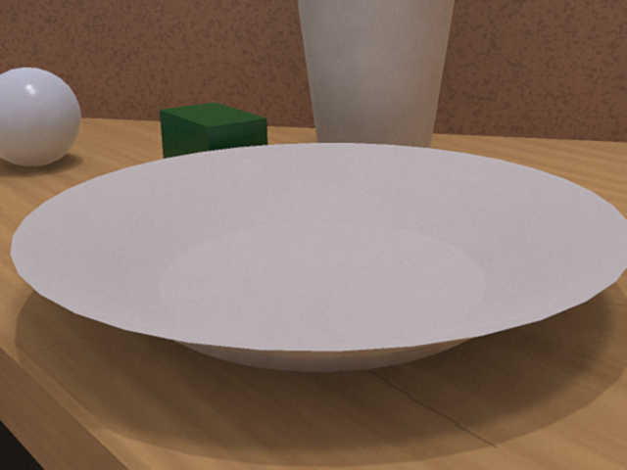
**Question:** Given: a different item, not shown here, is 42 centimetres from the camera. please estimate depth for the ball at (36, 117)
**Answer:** approximately 34 centimetres

